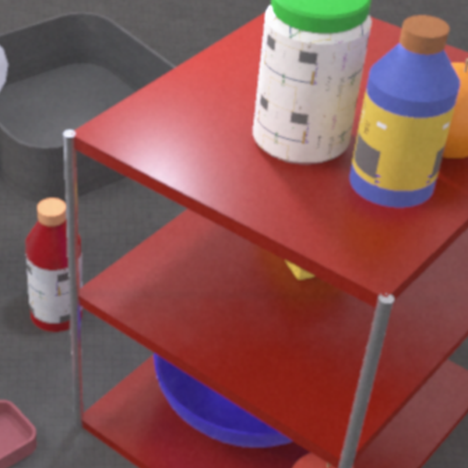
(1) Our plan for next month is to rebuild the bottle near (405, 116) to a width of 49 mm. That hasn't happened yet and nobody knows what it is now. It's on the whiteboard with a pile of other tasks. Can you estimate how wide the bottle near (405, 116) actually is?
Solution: I'd estimate 60 mm.
